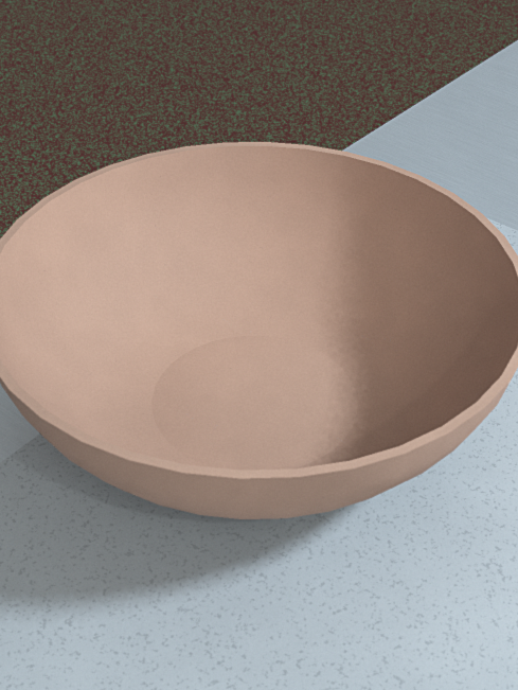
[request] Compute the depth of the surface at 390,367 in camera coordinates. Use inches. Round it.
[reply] Estimated at 17 inches.
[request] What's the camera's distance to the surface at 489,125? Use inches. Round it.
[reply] About 23 inches from the camera.
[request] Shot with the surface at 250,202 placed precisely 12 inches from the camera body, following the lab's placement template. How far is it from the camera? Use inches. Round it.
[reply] You said it's 12 inches.
